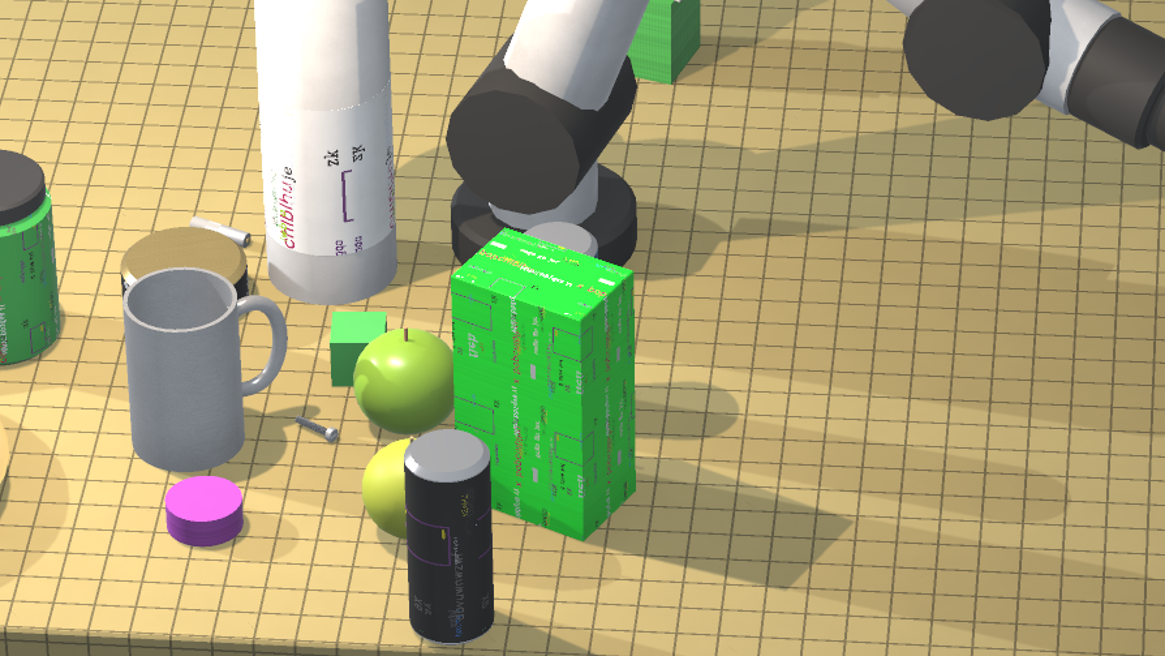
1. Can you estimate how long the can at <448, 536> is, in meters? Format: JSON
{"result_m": 0.14}
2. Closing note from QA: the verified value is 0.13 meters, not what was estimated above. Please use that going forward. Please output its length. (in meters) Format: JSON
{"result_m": 0.13}
